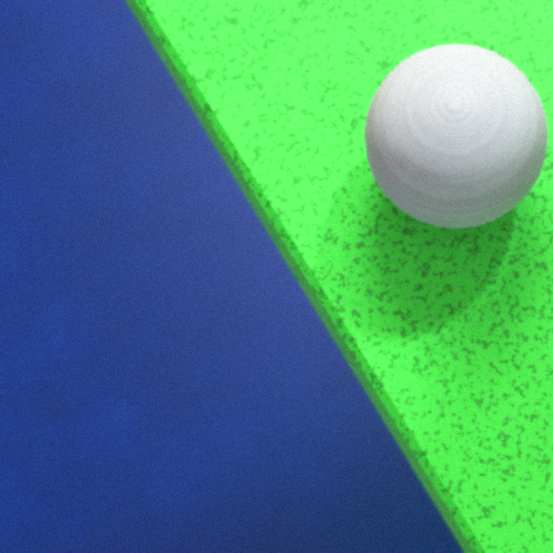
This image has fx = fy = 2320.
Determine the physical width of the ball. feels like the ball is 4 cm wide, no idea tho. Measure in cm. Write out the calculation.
Distance ≈ 53.2 cm
Edges: (391, 71), (520, 200)
Size in pixels = √((520 − 391)² + (200 − 71)²) = 182 px
Actual size = distance × size in pixels / focal length = 53.2 × 182 / 2320 = 4.2 cm
